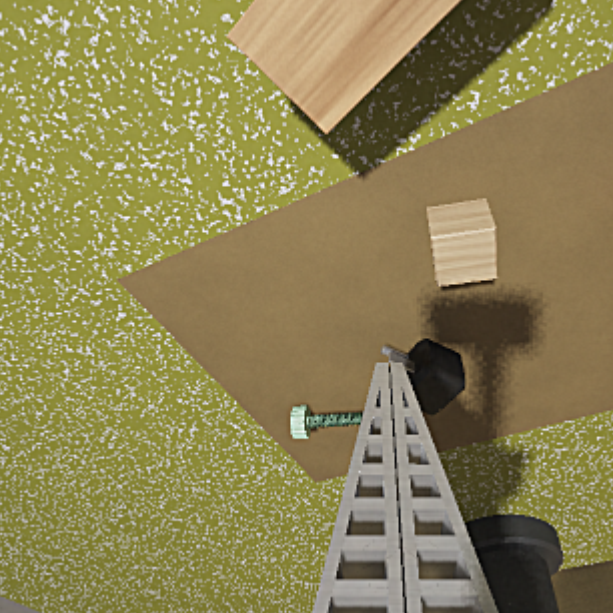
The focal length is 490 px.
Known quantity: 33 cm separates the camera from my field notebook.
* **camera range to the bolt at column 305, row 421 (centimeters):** 29.2
